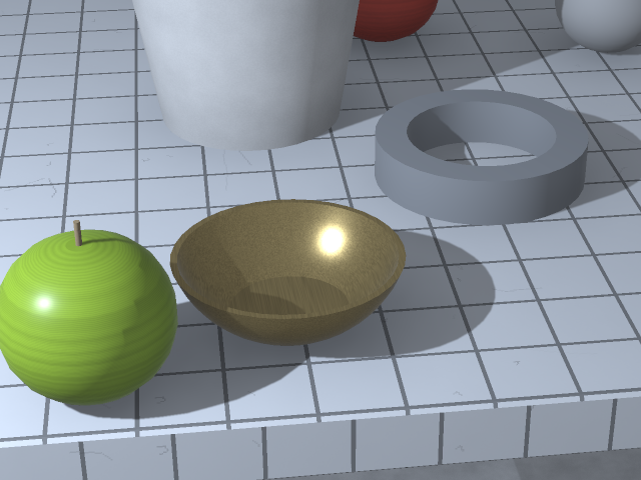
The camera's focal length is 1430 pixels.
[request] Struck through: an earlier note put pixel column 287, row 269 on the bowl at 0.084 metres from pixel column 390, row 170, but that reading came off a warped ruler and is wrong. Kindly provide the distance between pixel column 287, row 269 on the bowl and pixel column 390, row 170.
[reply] It comes to 0.093 metres.
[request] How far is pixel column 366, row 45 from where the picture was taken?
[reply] 0.892 metres from the camera.
